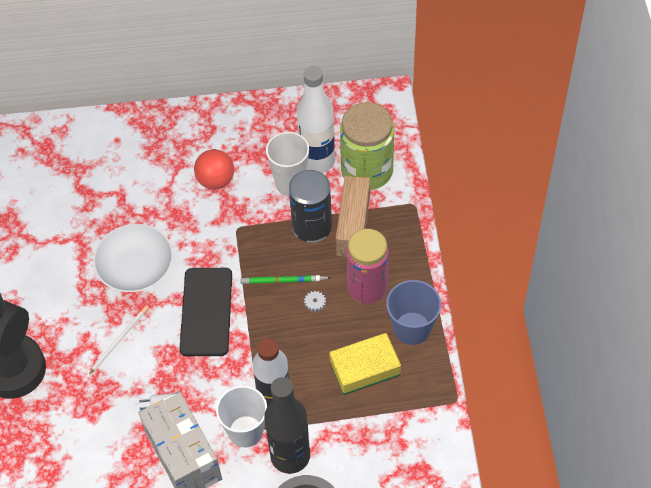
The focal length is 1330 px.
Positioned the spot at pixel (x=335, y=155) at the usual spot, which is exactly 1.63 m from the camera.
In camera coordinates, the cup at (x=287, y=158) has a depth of 1.59 m.
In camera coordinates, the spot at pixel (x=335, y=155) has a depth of 1.63 m.
